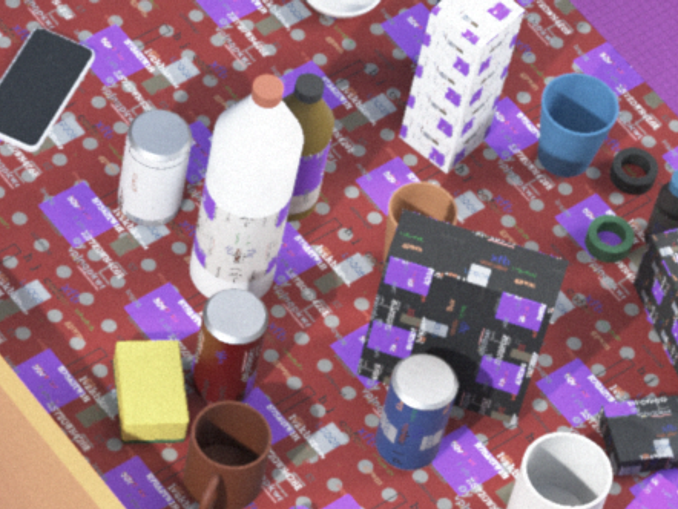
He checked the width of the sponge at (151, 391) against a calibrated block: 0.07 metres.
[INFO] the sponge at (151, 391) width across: 0.07 metres
